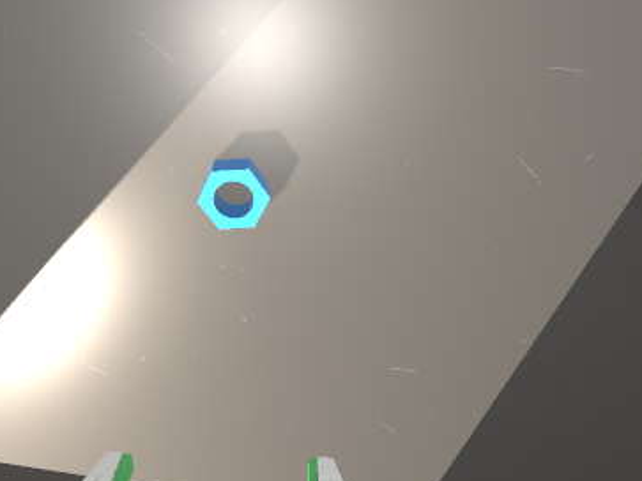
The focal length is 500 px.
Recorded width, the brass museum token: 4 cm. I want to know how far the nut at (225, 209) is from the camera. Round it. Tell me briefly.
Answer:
I'd say 32 cm.
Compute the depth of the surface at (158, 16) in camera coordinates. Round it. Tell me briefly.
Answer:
Its depth is about 27 cm.
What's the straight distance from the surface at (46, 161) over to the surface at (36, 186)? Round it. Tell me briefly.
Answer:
About 2 cm apart.
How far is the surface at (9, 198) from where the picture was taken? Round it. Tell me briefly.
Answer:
The surface at (9, 198) sits about 31 cm away.
